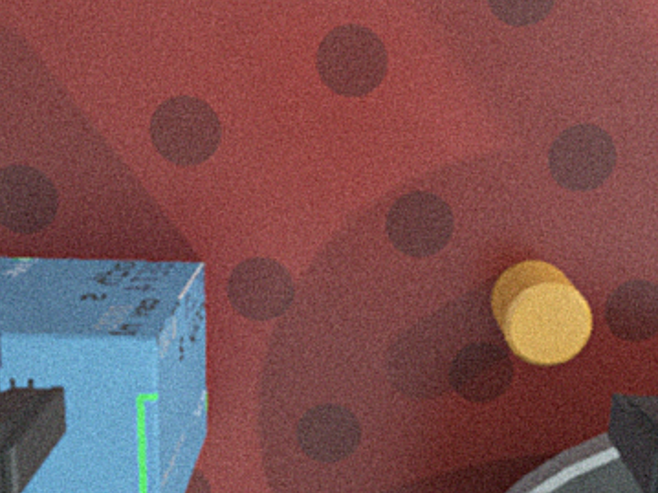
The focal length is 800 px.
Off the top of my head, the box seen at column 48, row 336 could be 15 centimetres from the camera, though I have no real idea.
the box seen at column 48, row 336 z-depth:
18.4 centimetres.
